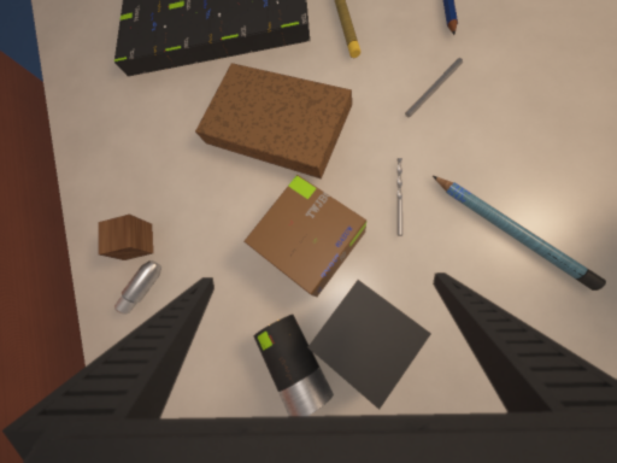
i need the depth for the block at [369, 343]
17 centimeters.
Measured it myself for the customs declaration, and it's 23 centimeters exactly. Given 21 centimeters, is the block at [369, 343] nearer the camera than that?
Nope.
